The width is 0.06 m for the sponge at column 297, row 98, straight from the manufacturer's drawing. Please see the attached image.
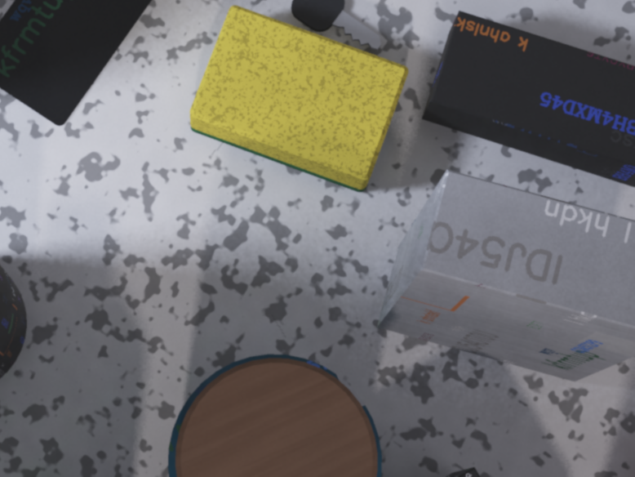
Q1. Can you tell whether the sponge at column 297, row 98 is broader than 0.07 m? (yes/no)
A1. no

